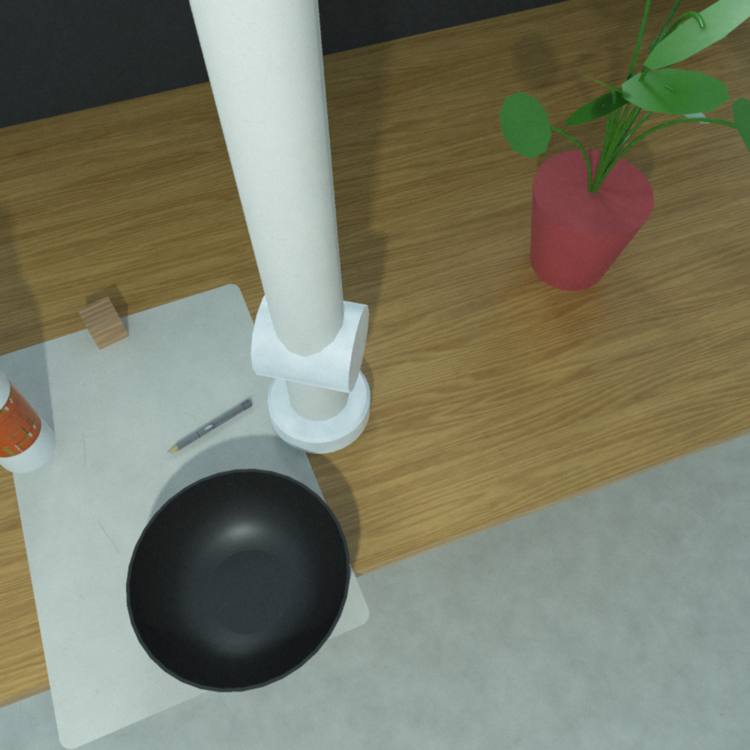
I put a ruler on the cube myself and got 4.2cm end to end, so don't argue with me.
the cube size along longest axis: 4.2cm.
